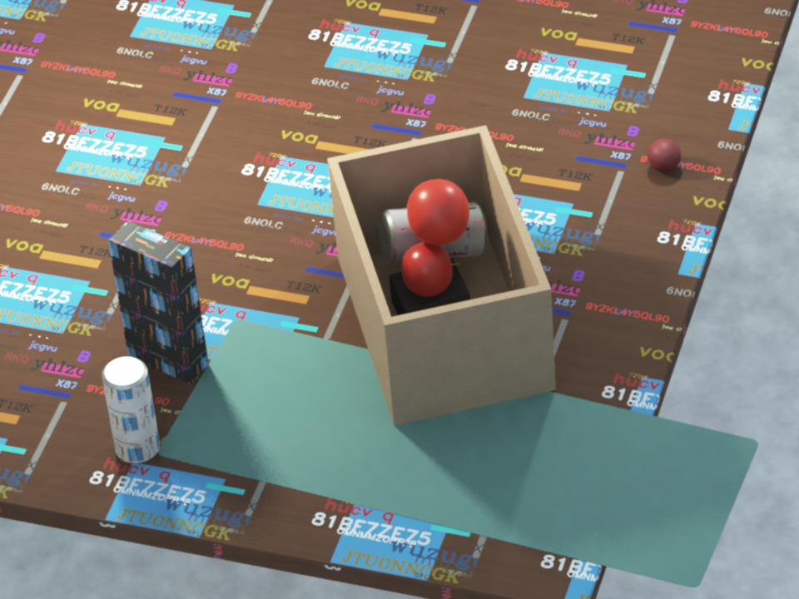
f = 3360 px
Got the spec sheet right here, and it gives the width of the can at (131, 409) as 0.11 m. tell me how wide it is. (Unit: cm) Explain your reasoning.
True size ≈ 11.0 cm (as stated)
No estimate is needed, so the answer is 11.0 cm.
